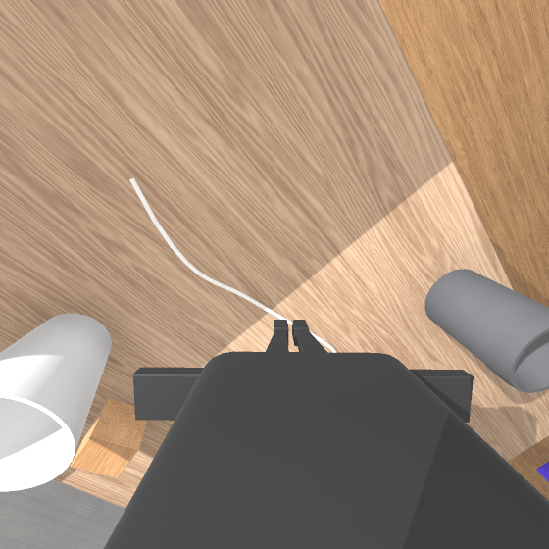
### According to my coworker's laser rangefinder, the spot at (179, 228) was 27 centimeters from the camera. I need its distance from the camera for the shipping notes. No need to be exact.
27 centimeters

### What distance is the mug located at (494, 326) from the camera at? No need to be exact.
27 centimeters

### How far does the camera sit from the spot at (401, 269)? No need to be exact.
33 centimeters

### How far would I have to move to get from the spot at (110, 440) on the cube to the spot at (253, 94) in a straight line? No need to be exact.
36 centimeters

